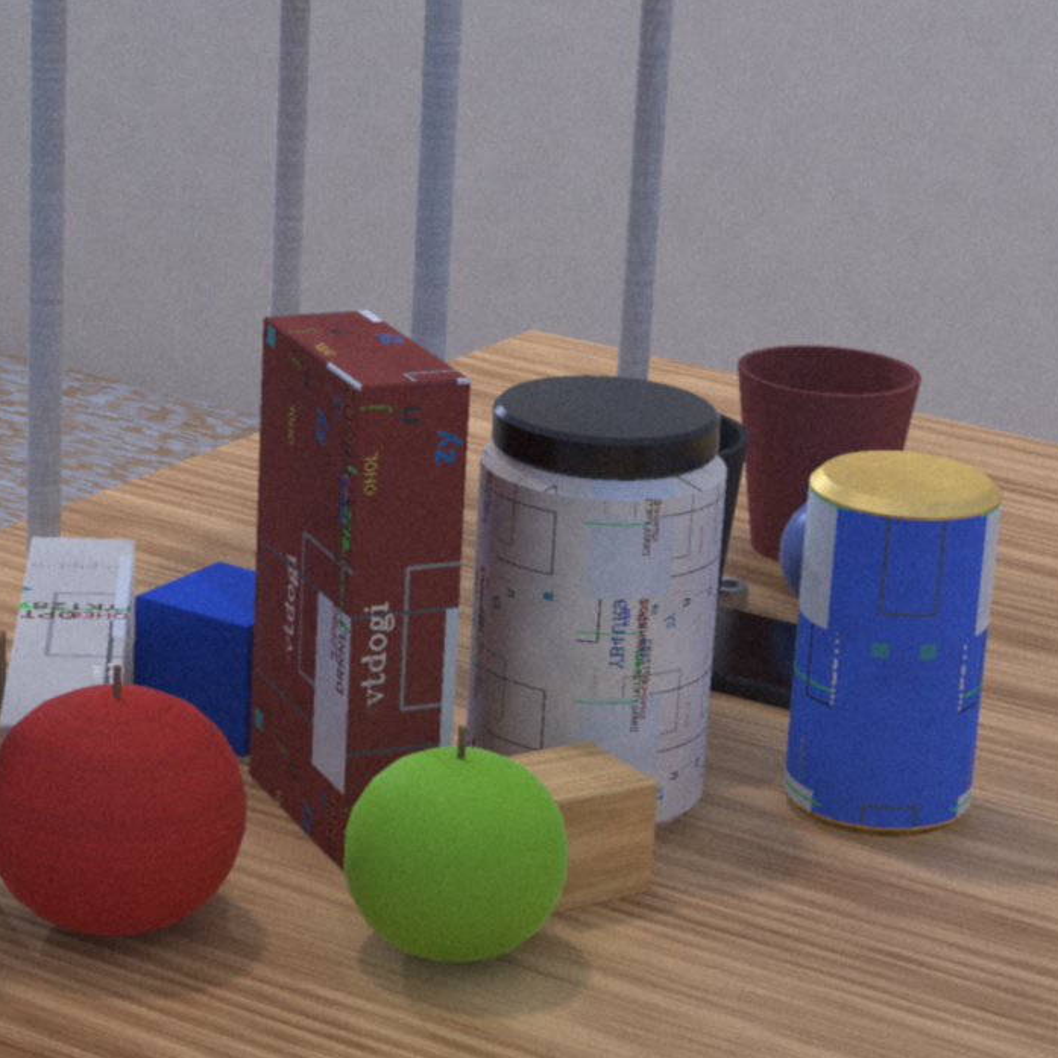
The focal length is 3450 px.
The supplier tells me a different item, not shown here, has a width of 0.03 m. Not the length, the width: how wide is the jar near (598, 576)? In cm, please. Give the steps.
Depth ≈ 116.6 cm
Endpoints: (474, 590), (715, 608)
Apparent size = √((715 - 474)² + (608 - 590)²) = 242 px
Actual size = depth × apparent size / focal length = 116.6 × 242 / 3450 = 8.2 cm
